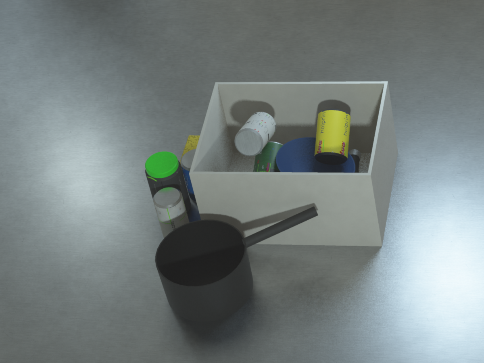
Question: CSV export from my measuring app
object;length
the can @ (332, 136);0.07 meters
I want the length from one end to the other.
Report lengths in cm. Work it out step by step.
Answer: Actual size = 7.0 cm (your figure)
Answer: 7.0 cm
